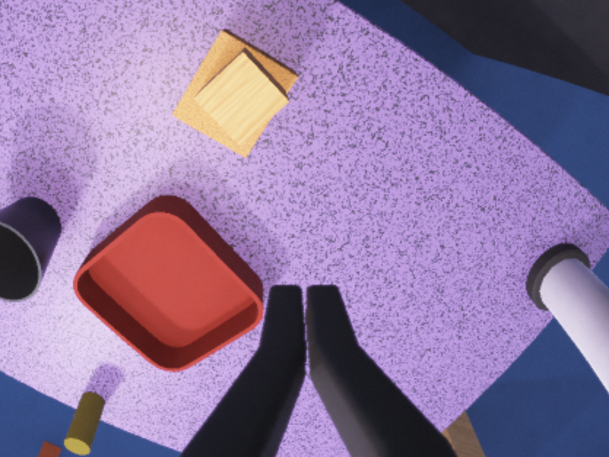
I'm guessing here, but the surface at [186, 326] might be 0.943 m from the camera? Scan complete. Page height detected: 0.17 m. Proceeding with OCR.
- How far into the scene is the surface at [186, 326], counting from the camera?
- I'd estimate 0.516 m.
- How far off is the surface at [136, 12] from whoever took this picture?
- About 0.365 m from the camera.
